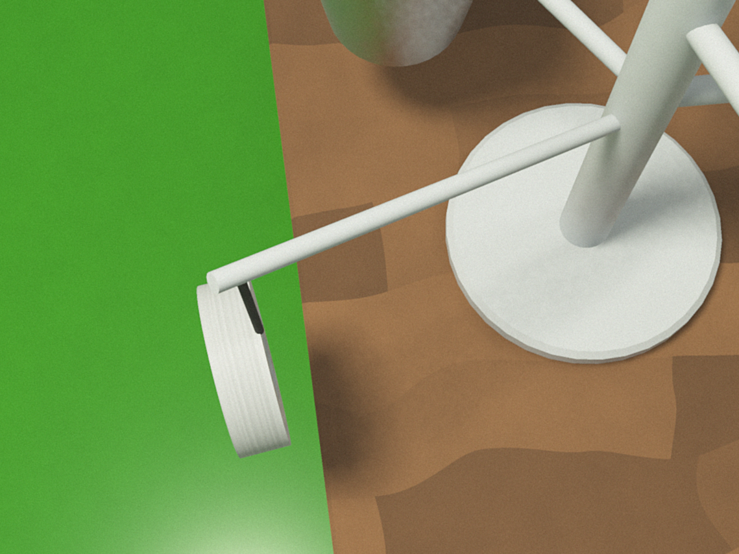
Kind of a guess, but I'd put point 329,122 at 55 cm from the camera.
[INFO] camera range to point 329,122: 56 cm.
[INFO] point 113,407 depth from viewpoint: 127 cm.
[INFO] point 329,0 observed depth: 45 cm.
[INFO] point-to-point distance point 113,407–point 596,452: 86 cm.
